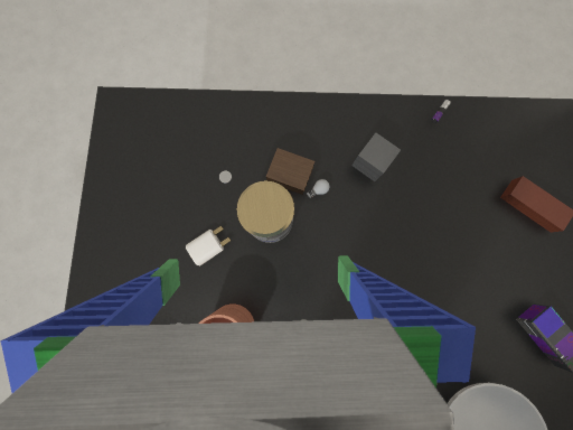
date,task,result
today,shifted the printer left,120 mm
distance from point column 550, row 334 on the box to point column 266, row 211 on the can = 446 mm
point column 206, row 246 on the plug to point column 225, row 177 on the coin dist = 121 mm
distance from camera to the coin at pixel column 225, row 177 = 488 mm
